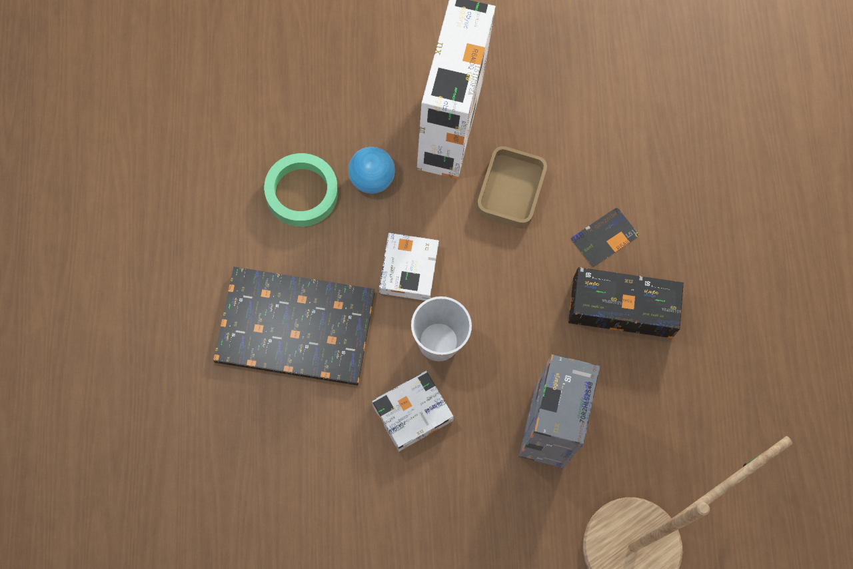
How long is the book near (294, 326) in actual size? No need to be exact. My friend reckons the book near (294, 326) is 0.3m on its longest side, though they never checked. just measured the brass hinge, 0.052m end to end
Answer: Probably 0.2m.
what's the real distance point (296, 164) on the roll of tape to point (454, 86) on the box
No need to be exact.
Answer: It comes to 0.3m.
